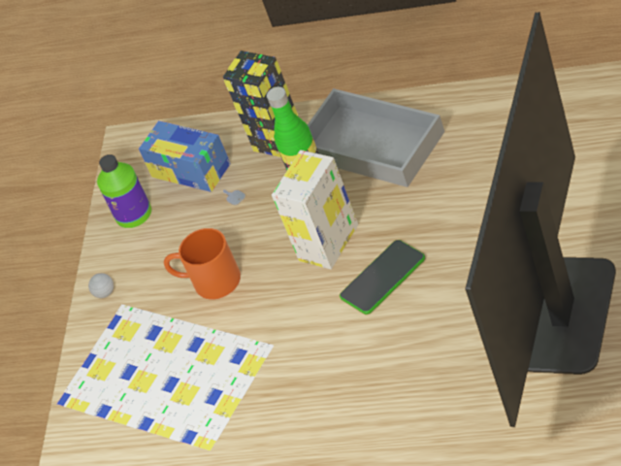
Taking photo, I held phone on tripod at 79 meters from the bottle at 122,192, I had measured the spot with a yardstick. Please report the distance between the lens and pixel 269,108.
3.44 meters
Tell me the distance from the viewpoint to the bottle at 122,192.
It looks closer to 3.46 meters, so I'd double-check that 79 meters.
